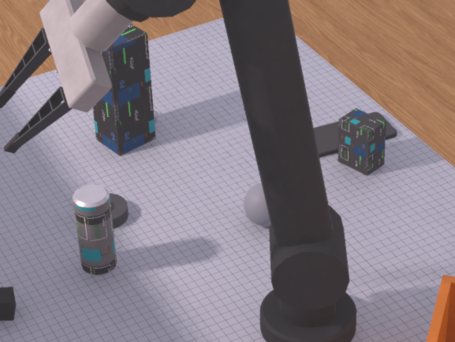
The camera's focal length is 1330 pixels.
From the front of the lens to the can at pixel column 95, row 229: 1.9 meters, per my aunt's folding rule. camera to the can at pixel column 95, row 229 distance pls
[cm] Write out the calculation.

Depth ≈ 190.0 cm (from the question)
No estimate is needed, so the answer is 190.0 cm.
